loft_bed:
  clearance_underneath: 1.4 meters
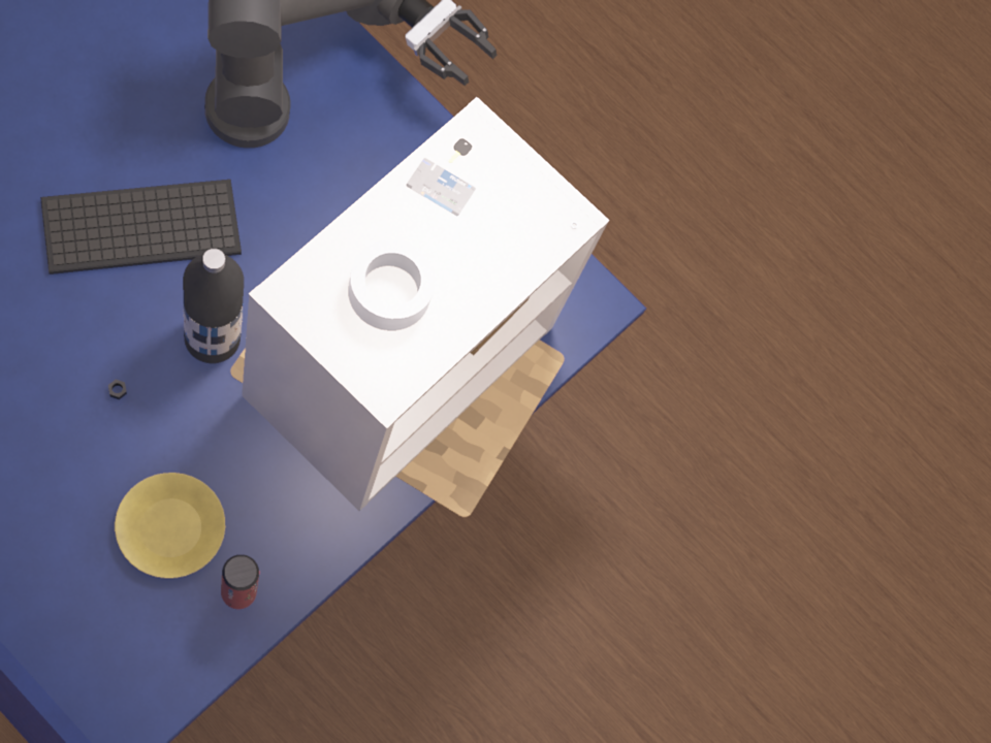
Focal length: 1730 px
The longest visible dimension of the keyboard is 0.3 meters.
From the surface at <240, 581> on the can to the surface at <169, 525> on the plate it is 0.2 meters.
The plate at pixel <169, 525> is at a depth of 2.6 meters.
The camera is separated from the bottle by 2.5 meters.
